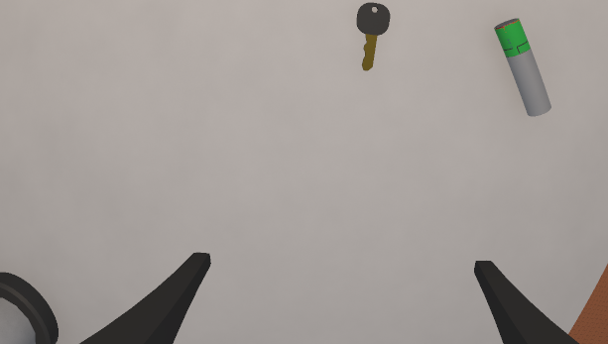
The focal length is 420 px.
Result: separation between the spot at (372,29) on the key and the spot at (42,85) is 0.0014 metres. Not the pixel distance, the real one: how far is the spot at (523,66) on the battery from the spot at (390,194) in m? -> 0.124 metres
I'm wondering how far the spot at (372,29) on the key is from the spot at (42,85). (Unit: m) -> Roughly 0.236 metres. The 0.0014 metres figure must have the wrong number or unit.
